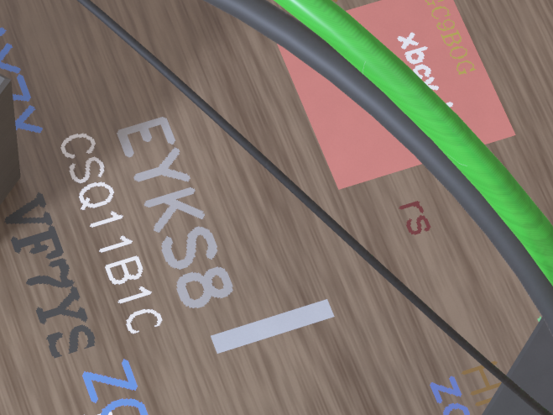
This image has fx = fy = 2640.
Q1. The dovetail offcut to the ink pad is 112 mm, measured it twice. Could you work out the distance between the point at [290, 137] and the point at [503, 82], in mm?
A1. ~111 mm

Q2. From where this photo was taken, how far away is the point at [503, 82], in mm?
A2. ~1322 mm

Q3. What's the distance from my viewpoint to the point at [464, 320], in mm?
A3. ~1261 mm

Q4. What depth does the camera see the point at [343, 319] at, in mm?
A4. ~1259 mm

